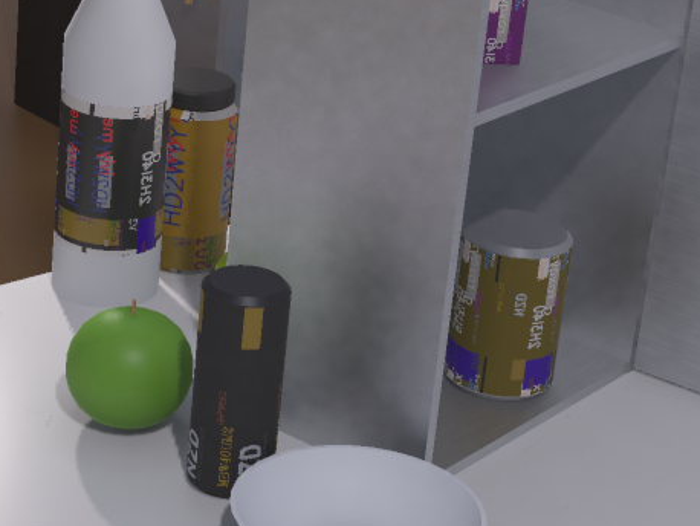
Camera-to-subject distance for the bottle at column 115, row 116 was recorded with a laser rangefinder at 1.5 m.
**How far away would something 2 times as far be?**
3 m

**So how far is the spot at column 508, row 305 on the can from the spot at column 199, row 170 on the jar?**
0.27 m

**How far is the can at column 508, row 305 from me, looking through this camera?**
1.44 m

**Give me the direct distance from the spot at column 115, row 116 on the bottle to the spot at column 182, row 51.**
1.48 m

